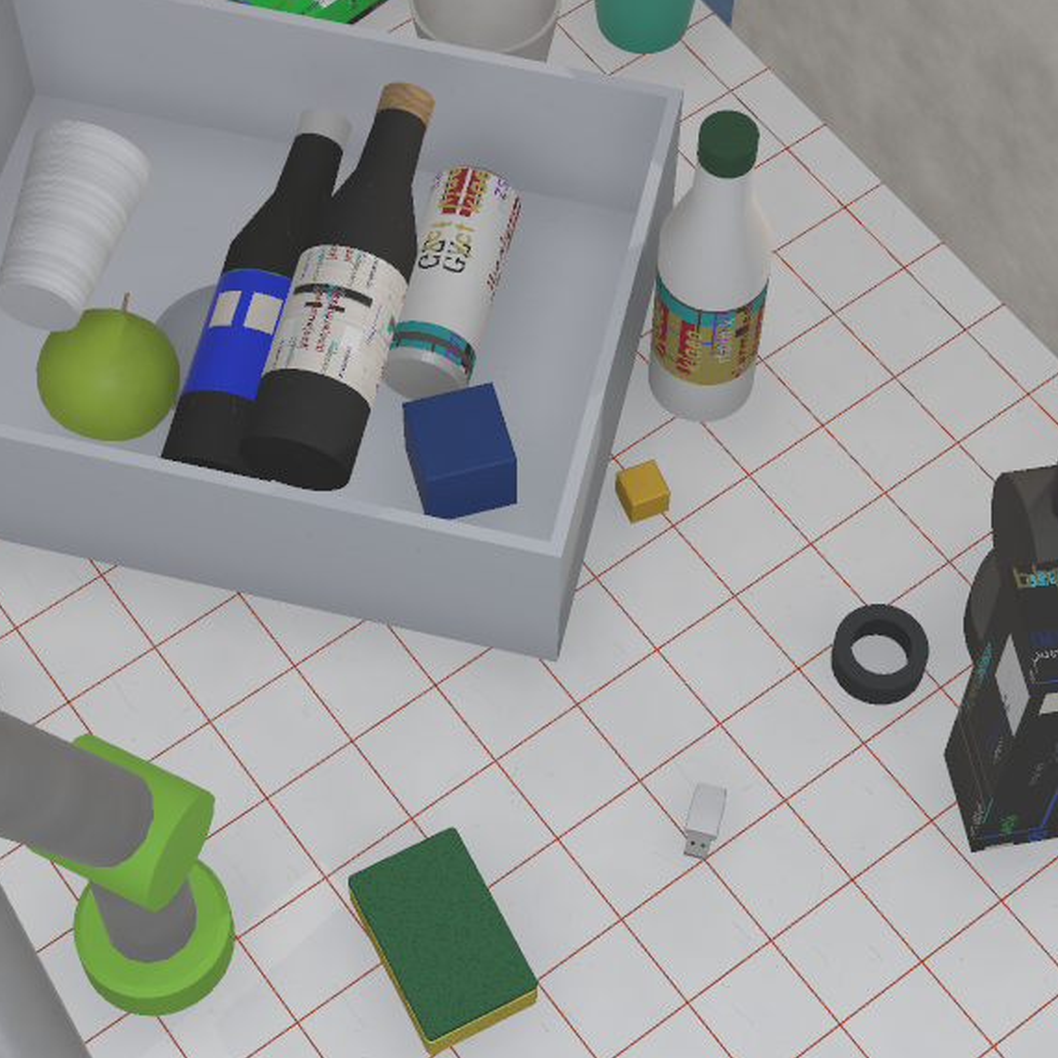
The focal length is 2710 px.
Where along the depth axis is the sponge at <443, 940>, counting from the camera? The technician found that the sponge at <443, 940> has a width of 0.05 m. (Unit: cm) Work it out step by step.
Physical span = 5.0 cm (from the question)
Endpoints: (386, 968), (499, 911)
Span in the image = sqrt((499 - 386)**2 + (968 - 911)**2) = 127 px
Depth = focal length * physical span / span in the image = 2710 * 5.0 / 127 = 106.7 cm
